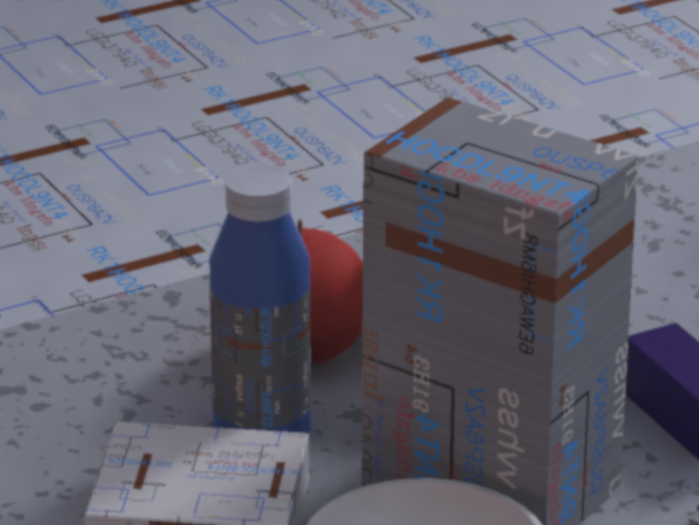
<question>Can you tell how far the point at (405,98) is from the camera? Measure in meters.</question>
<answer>3.78 metres</answer>
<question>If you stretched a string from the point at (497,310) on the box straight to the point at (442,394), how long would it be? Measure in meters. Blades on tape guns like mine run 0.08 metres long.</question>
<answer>0.06 metres</answer>
